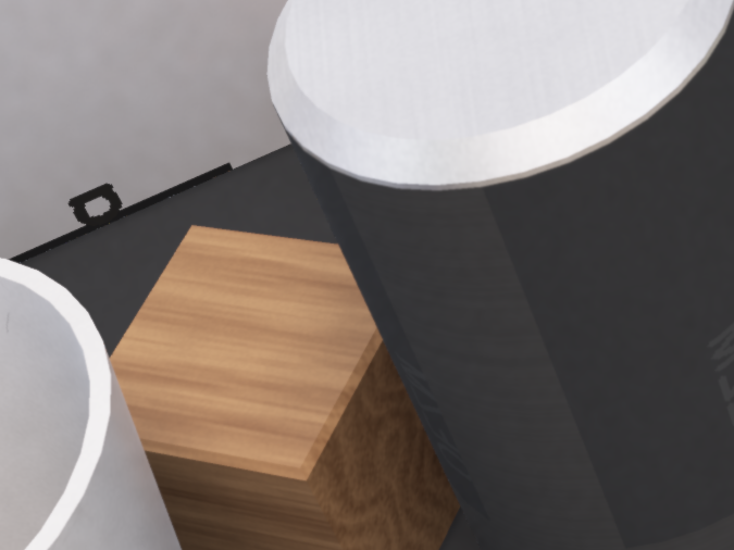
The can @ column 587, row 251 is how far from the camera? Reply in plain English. It's 317 millimetres away.
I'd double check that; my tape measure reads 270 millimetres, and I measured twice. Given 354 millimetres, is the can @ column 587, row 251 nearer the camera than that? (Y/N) Y
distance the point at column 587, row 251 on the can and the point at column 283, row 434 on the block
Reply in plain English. Straight line: 73 millimetres.
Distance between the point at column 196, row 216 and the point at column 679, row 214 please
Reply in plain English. Straight line: 169 millimetres.
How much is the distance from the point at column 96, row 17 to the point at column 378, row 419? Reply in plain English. I get 102 millimetres.
